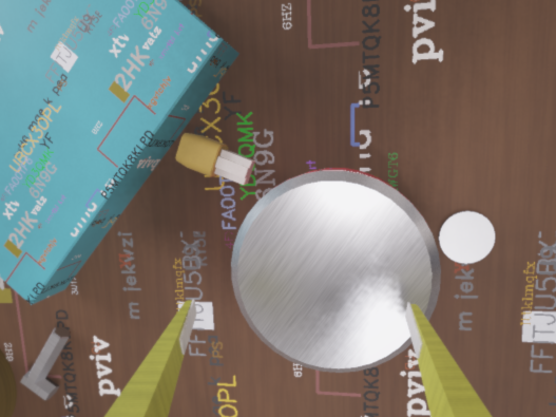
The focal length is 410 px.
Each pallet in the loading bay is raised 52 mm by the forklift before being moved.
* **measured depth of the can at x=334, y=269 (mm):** 159
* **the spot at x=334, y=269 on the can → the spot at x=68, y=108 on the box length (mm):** 135
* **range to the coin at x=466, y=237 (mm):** 179
